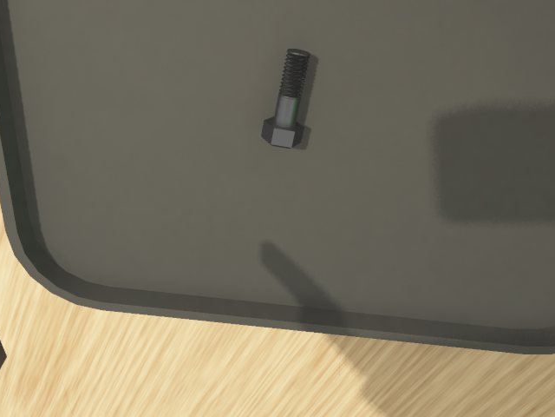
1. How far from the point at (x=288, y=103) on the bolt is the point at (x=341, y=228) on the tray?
60 mm.
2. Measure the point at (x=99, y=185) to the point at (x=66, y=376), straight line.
120 mm.
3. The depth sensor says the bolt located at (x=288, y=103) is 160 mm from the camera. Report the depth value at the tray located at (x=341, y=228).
197 mm.
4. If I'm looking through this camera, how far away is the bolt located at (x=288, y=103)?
160 mm.
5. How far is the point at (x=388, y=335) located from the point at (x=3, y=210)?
171 mm.
